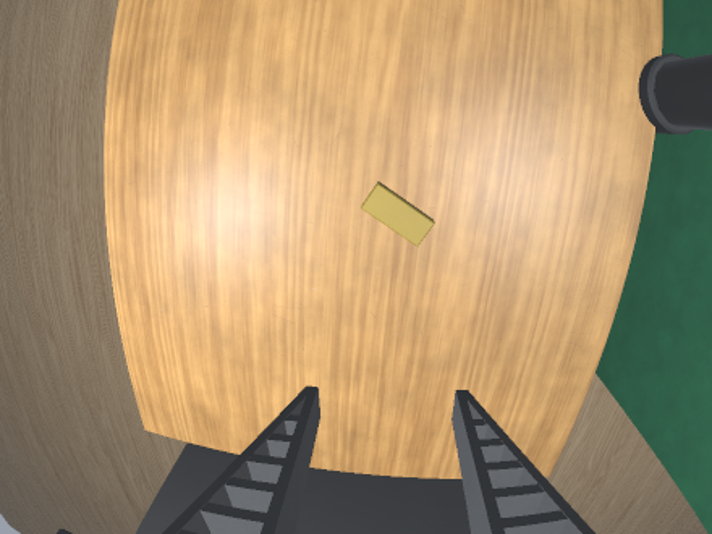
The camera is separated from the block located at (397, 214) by 36 cm.
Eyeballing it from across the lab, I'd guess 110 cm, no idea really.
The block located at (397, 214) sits 36 cm from the camera.
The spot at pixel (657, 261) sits 58 cm from the camera.
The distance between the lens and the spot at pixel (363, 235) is 39 cm.
